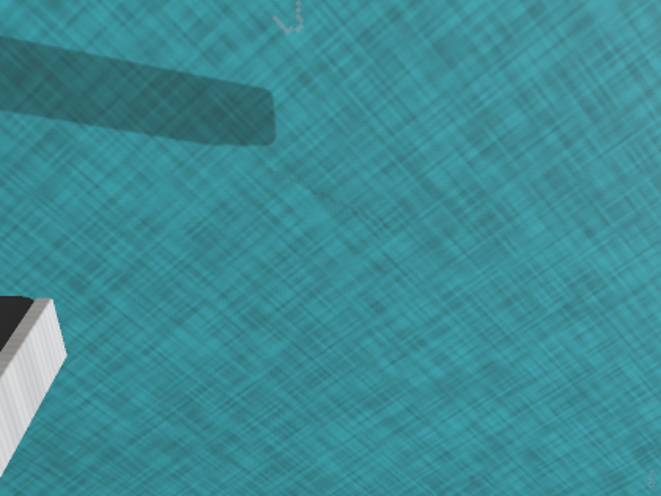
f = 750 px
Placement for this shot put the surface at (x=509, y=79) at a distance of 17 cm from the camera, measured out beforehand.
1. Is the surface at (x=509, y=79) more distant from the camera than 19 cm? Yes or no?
No.
